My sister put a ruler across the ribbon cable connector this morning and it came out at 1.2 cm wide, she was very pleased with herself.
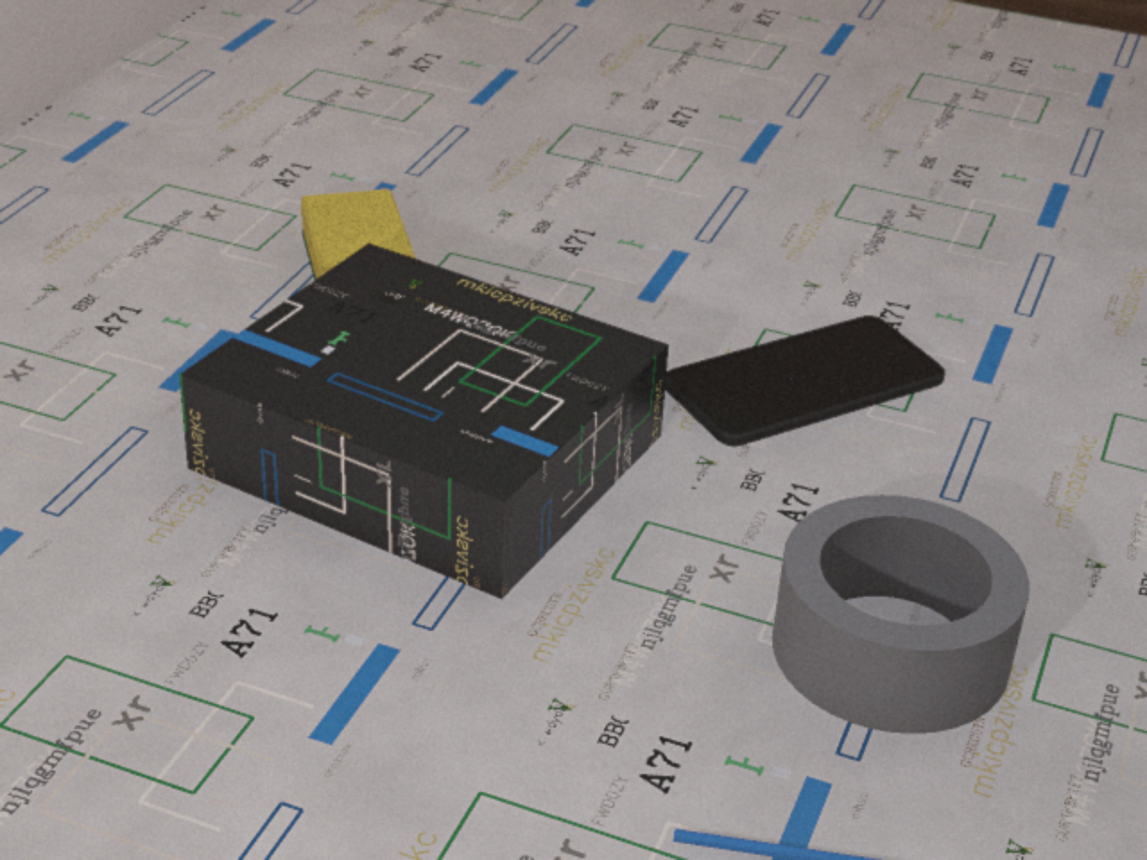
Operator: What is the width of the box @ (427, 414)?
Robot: 20.3 cm
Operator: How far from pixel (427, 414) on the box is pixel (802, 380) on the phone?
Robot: 23.5 cm
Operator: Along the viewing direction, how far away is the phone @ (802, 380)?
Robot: 101.2 cm
